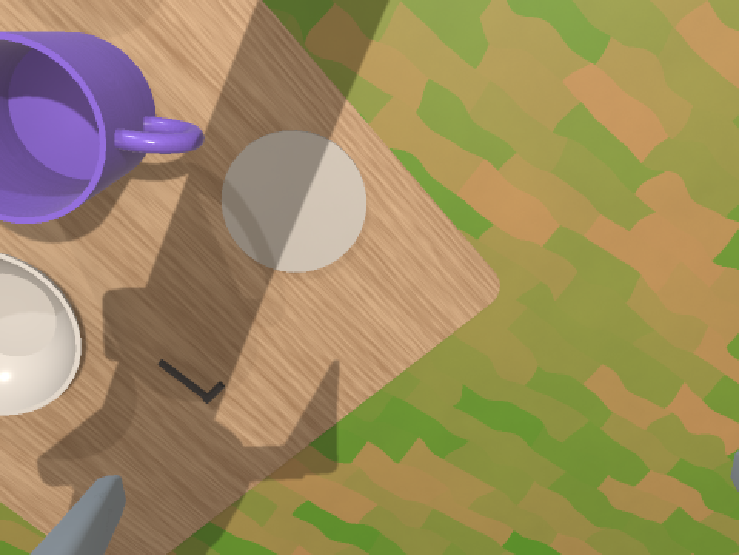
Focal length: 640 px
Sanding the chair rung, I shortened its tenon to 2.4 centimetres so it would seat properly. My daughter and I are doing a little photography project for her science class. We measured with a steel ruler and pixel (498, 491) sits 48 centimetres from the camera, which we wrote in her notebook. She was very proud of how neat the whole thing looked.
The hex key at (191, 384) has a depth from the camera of 43 centimetres.
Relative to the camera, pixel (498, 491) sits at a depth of 48 centimetres.
